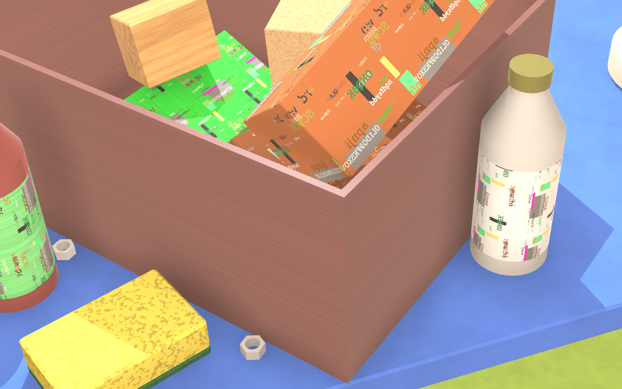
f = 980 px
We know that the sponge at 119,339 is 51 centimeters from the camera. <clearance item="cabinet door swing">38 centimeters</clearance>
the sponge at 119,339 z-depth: 51 centimeters.
